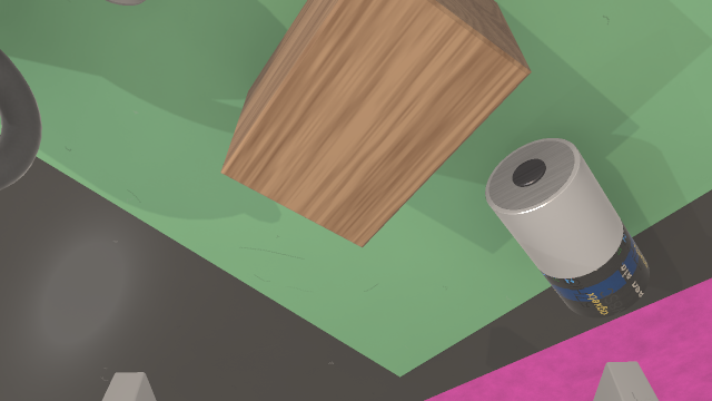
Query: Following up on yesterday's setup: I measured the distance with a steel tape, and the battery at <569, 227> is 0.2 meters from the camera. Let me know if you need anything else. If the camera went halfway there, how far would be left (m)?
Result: 0.1
